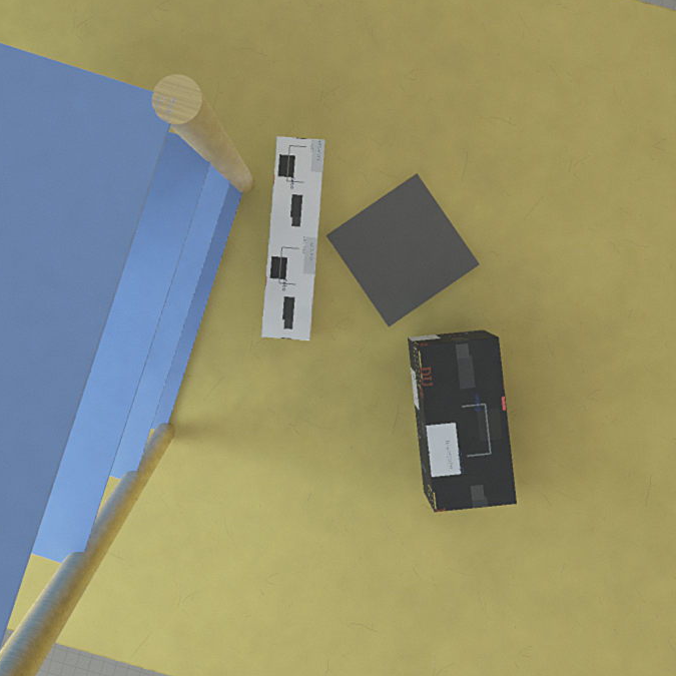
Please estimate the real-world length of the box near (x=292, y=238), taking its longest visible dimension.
0.181 m
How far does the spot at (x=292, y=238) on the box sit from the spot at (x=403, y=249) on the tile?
0.109 m
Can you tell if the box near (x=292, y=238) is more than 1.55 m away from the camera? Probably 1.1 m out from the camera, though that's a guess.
nope
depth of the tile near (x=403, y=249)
1.136 m
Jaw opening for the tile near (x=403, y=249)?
0.102 m
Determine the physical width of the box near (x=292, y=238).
0.043 m
